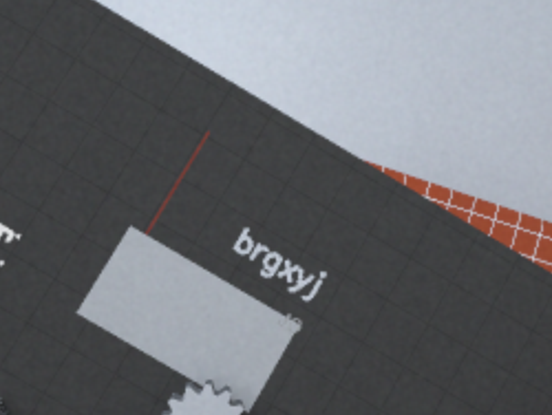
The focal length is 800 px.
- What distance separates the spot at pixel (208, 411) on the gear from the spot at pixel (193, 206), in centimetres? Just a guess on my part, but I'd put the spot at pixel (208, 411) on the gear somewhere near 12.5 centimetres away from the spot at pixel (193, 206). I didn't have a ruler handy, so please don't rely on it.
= 9.8
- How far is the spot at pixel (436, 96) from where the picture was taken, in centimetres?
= 116.7
